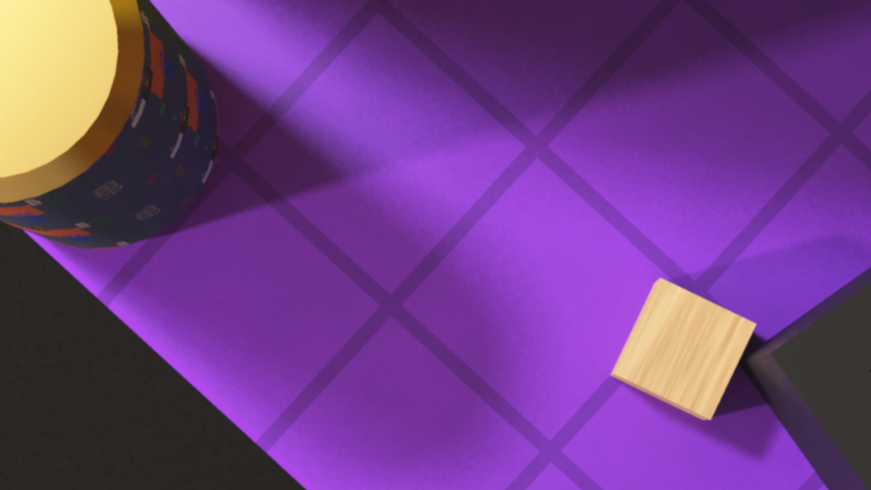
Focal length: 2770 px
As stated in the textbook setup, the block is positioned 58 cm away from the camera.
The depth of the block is 58 cm.
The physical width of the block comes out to 2.3 cm.
